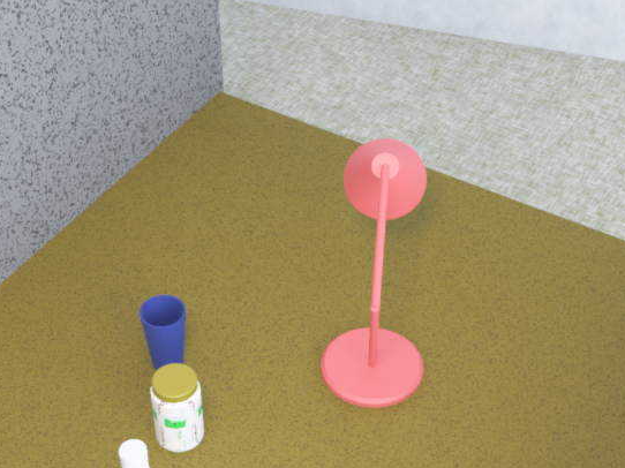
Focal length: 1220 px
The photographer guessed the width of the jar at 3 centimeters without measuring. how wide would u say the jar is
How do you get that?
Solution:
Distance from the camera ≈ 164.6 cm
Edge pixels: (154, 410), (200, 404)
Size in pixels = √((200 - 154)² + (410 - 404)²) = 46 px
Physical size = distance from the camera × size in pixels / focal length = 164.6 × 46 / 1220 = 6.2 cm
